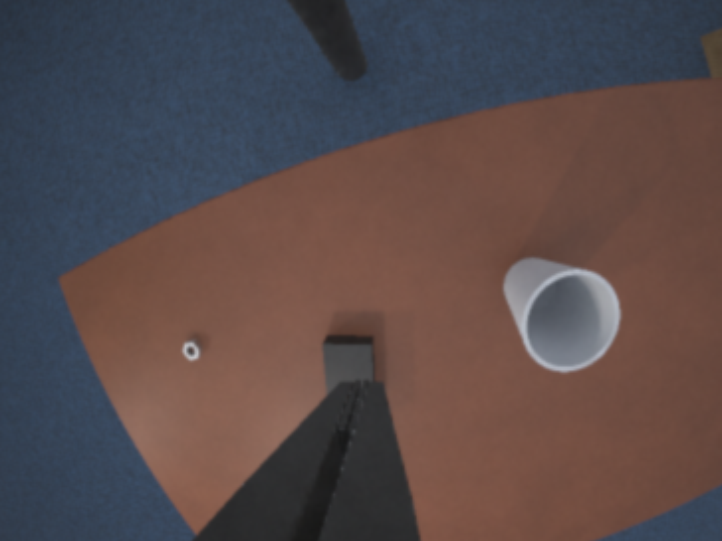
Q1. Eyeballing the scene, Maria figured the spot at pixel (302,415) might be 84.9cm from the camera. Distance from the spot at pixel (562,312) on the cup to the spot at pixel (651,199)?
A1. 13.8cm

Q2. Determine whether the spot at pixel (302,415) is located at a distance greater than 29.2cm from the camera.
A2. Yes

